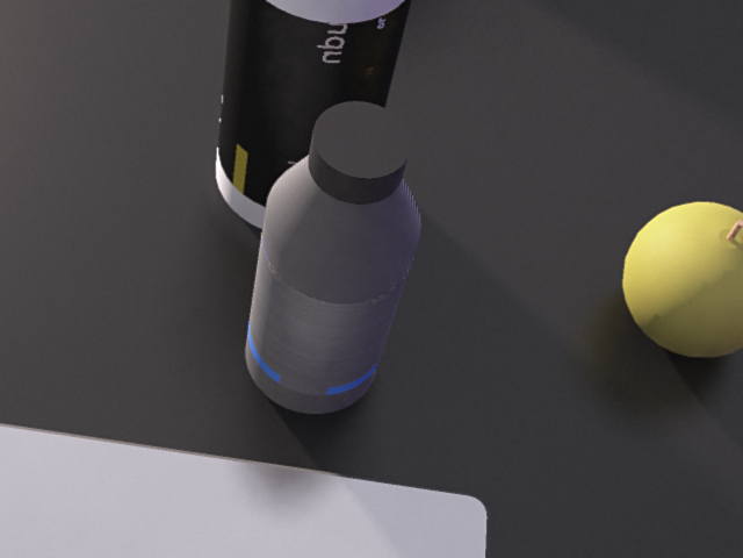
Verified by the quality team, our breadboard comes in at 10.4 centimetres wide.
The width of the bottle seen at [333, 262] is 5 centimetres.
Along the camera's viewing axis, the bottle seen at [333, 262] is 39.6 centimetres out.
